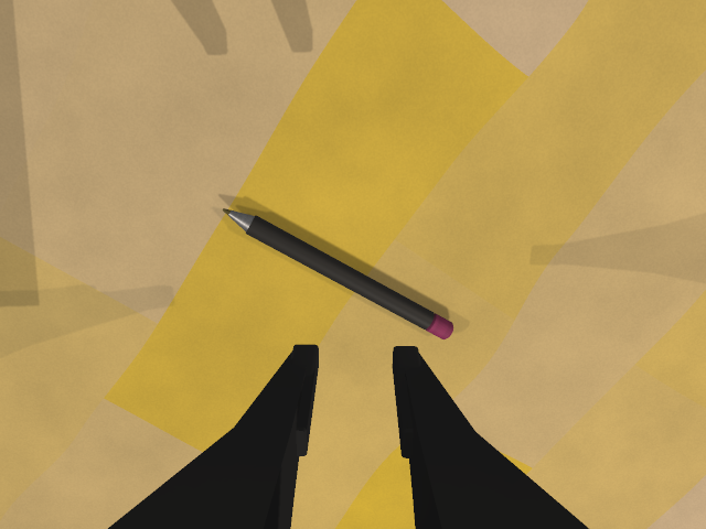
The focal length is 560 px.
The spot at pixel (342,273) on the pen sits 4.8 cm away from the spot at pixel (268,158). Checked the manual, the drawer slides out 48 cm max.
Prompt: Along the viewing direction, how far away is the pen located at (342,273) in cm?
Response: Approx. 19.9 cm.

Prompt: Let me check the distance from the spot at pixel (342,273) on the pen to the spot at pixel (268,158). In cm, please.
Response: 4.8 cm.

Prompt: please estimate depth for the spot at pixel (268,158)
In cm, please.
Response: Approx. 19.1 cm.

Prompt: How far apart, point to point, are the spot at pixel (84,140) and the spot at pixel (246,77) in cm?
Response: Approx. 5.9 cm.

